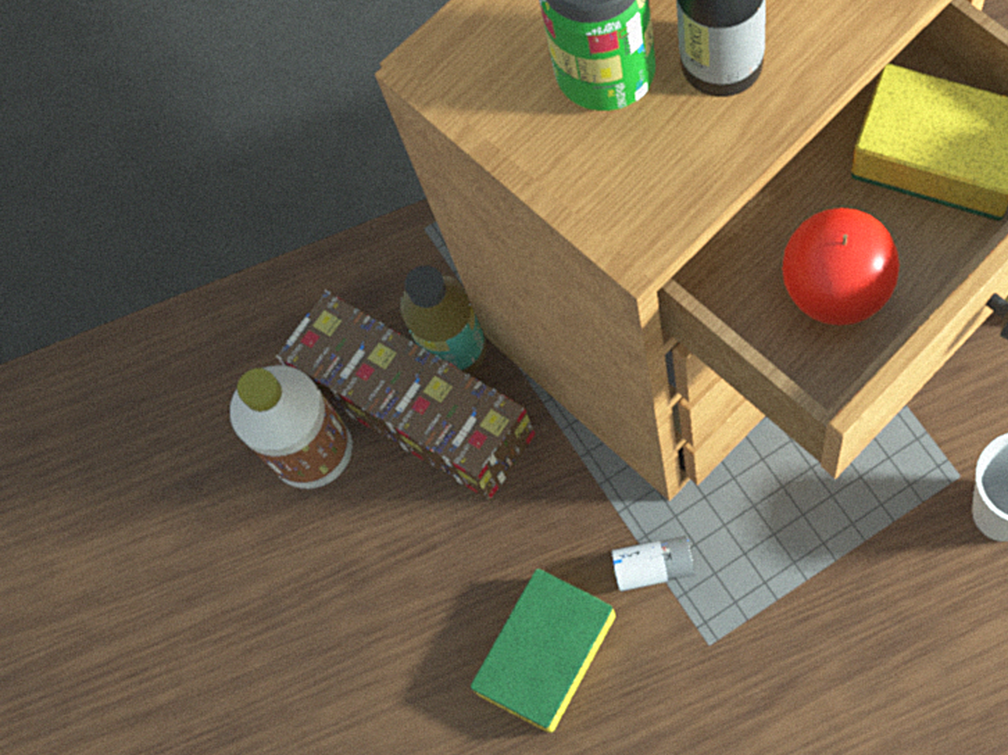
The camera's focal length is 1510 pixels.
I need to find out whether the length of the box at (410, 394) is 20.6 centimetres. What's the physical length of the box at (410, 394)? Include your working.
Distance from the camera ≈ 123.2 cm
Edge pixels: (298, 327), (517, 460)
Apparent size = √((517 − 298)² + (460 − 327)²) = 256 px
Real size = distance from the camera × apparent size ÷ focal length = 123.2 × 256 ÷ 1510 = 20.9 cm
